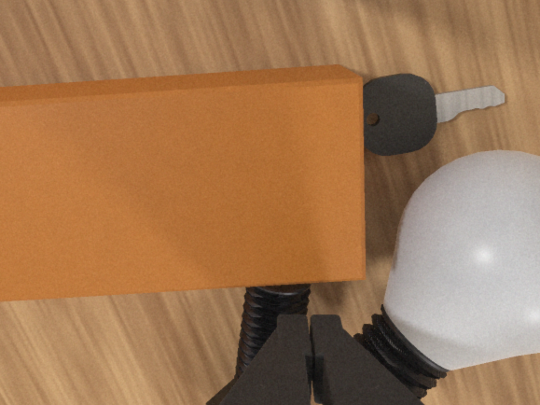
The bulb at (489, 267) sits 12.5cm from the camera.
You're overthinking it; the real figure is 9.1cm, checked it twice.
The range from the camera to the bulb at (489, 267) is 9.1cm.
